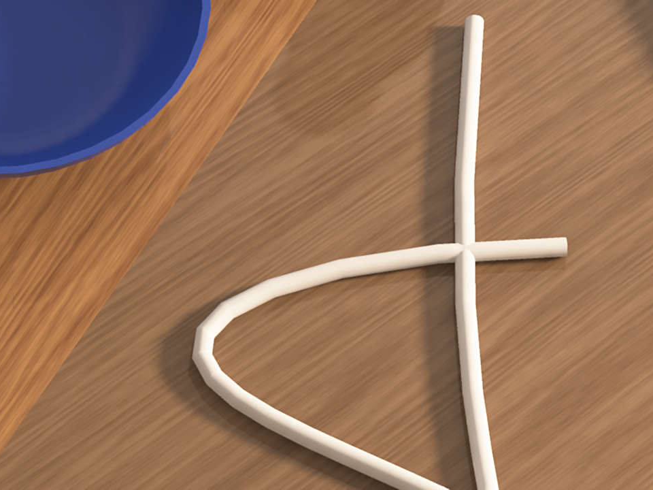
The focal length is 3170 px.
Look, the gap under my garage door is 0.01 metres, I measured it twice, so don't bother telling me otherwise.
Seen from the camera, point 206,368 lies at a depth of 1.091 metres.
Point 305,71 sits 1.172 metres from the camera.
